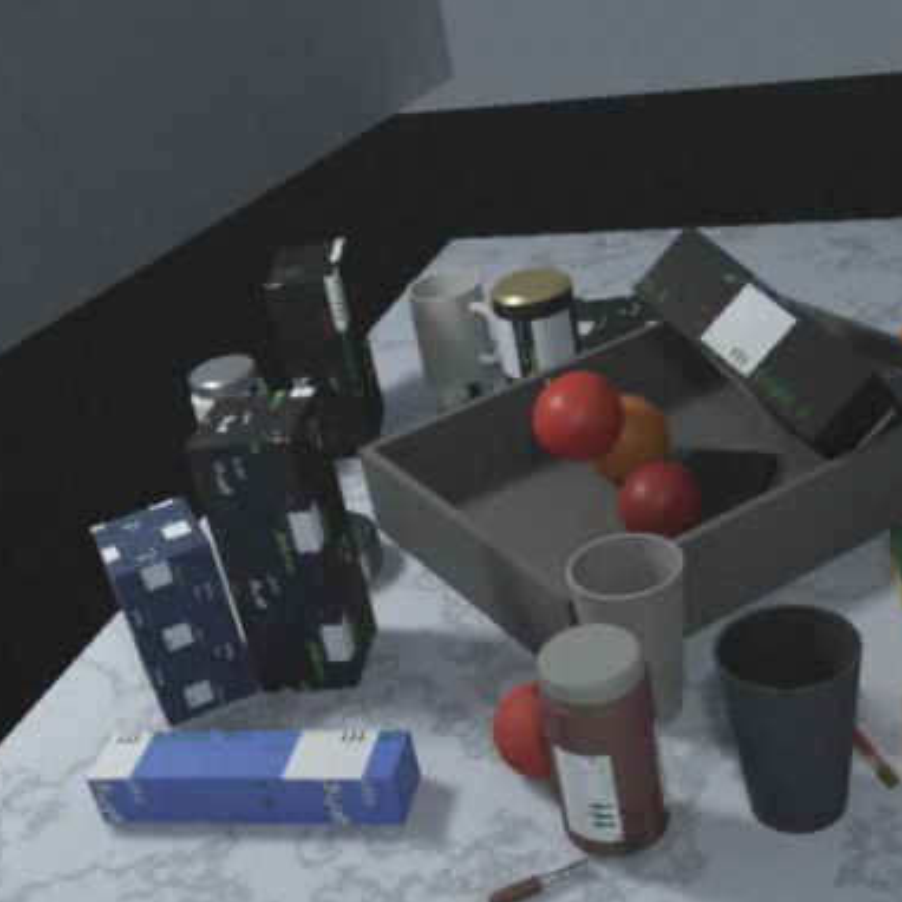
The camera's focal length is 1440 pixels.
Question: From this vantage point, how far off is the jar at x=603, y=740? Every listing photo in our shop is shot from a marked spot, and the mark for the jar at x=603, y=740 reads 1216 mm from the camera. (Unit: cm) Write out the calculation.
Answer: Distance from the camera = 121.6 cm (from the question)
Answer: 121.6 cm
